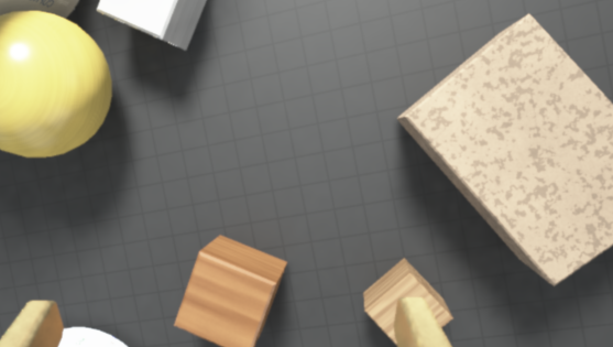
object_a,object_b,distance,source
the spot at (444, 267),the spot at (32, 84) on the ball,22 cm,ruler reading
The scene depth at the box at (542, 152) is 21.3 cm.
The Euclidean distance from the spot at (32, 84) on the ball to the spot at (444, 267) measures 22 cm.
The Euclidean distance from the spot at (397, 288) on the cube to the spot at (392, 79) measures 10.5 cm.
